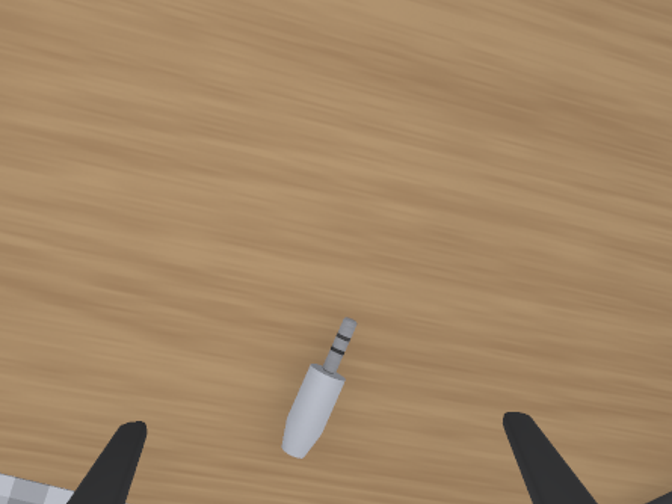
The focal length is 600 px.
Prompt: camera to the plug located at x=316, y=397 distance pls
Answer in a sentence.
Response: The plug located at x=316, y=397 has a depth from the camera of 14.2 centimeters.

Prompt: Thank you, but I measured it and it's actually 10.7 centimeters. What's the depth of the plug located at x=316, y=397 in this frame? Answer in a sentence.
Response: In camera coordinates, the plug located at x=316, y=397 has a depth of 10.7 centimeters.

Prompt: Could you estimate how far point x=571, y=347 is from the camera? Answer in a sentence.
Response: Point x=571, y=347 is at a depth of 12.3 centimeters.

